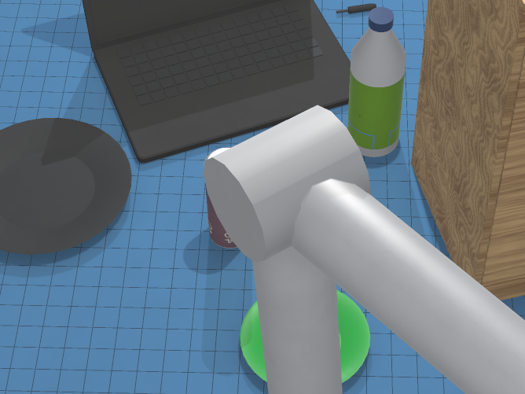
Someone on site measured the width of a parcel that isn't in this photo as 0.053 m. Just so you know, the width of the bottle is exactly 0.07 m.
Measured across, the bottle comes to 0.07 m.
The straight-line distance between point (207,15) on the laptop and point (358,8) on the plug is 0.23 m.
